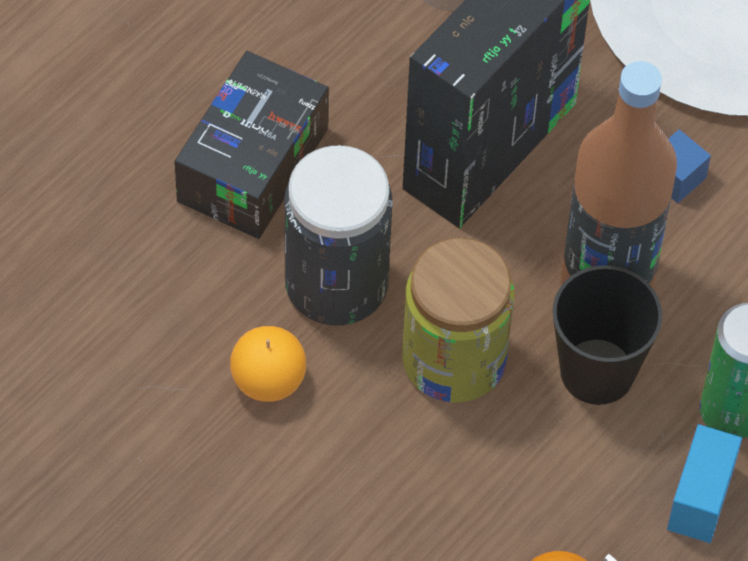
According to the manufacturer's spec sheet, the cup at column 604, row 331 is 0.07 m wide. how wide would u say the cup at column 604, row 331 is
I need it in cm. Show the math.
Real size = 7.0 cm (from the question)
There's nothing to calculate: the width is 7.0 cm.
